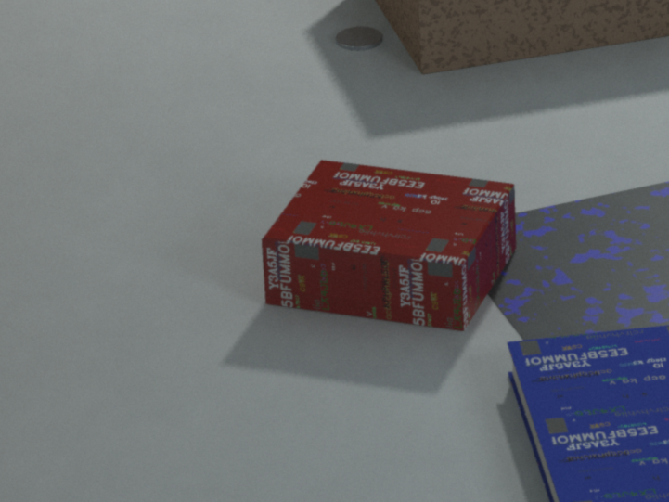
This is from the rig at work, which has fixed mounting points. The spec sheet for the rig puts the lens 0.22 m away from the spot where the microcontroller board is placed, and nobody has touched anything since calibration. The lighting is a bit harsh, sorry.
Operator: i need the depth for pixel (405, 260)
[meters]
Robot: Close to 1.47 m.
